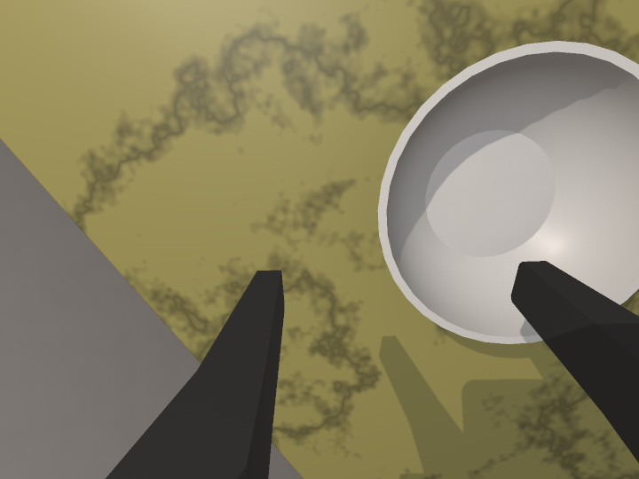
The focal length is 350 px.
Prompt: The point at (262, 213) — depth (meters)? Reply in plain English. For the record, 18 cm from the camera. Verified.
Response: That's 0.18 m.

